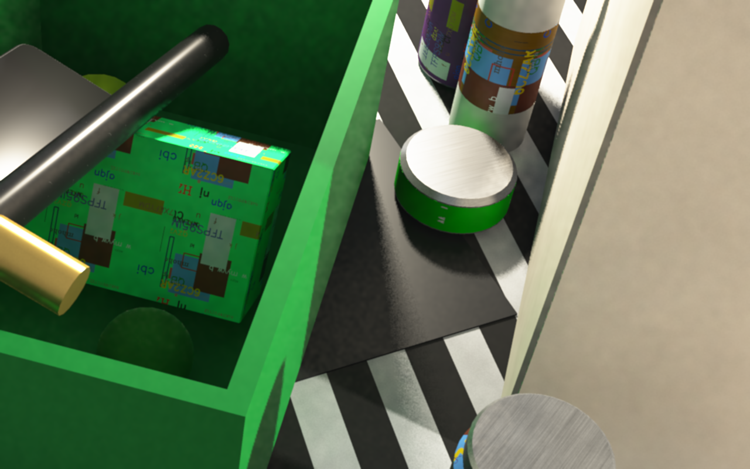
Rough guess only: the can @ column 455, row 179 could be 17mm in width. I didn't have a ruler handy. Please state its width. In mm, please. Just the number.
83
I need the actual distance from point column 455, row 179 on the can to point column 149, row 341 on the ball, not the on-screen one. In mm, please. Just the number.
268
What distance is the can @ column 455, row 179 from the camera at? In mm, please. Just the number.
904
